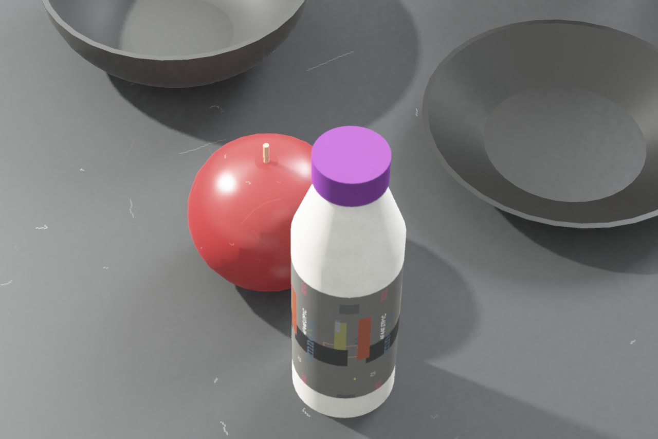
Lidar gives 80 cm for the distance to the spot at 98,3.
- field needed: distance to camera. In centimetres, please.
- 80 cm
